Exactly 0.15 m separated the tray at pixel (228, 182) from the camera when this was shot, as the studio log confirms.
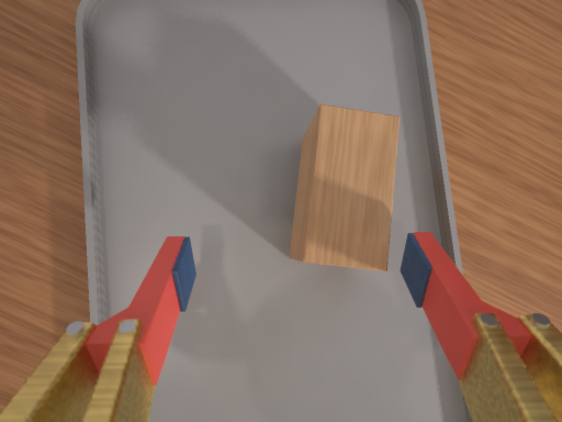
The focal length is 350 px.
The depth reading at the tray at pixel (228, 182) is 0.15 m.
